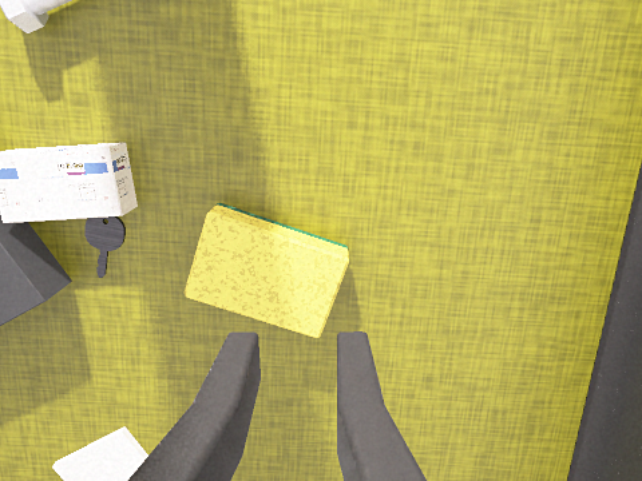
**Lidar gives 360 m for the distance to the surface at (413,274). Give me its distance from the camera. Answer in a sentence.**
About 363 millimeters, going by the photo. Is 360 m a typo?

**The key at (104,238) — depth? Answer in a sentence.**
It's 359 millimeters away.

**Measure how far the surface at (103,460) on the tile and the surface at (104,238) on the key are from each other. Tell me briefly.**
Around 183 millimeters.

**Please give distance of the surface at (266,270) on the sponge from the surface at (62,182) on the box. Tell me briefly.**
Around 136 millimeters.

